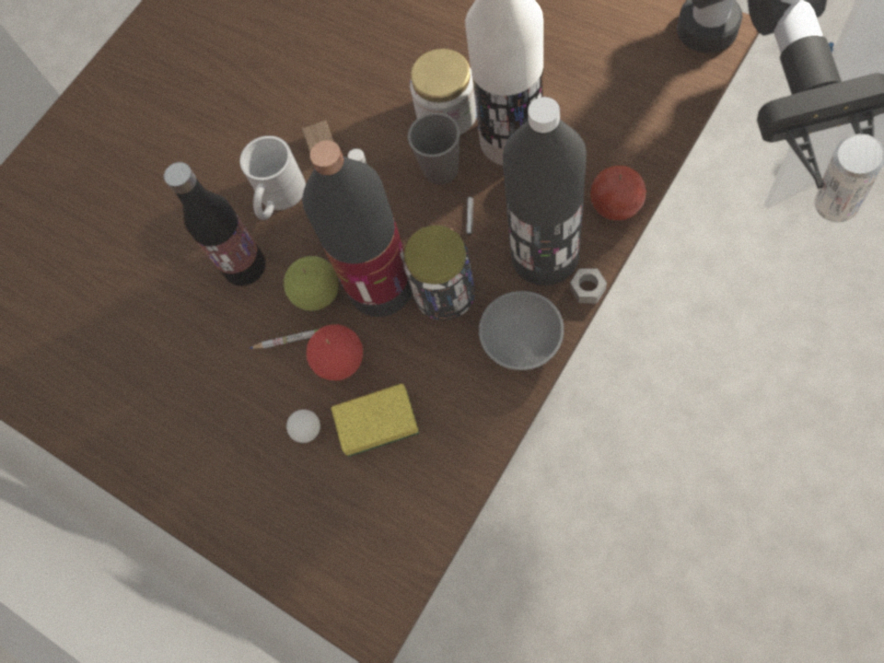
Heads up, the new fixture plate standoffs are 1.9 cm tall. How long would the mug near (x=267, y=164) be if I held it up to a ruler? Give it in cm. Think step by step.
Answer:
Distance from the camera ≈ 118.0 cm
Edge pixels: (253, 141), (285, 208)
Apparent span = sqrt((285 - 253)^2 + (208 - 141)^2) = 74 px
Focal length ≈ 870 px
Real span = distance from the camera * apparent span / focal length = 118.0 * 74 / 870 = 10.0 cm
